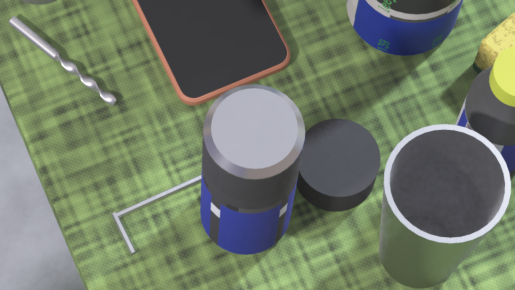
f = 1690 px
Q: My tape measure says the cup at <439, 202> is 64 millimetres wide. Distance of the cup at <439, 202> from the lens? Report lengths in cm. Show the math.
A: Physical size = 6.4 cm (as stated)
Endpoints: (387, 161), (478, 243)
Size in pixels = √((478 − 387)² + (243 − 161)²) = 122 px
Distance from the camera = focal length × physical size / size in pixels = 1690 × 6.4 / 122 = 88.7 cm
